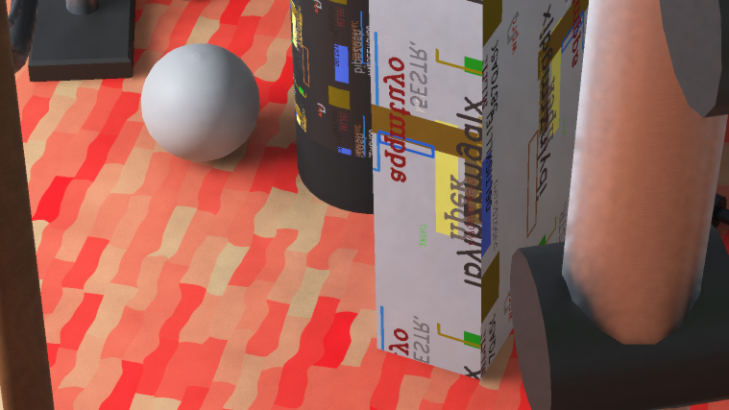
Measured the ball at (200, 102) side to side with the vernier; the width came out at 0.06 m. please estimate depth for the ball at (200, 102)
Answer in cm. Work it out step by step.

Actual size ≈ 6.0 cm, as given
Edge pixels: (141, 102), (259, 102)
Apparent size = 259 - 141 = 118 px
Focal length ≈ 2910 px
Depth = focal length · actual size / apparent size = 2910 · 6.0 / 118 = 148.0 cm
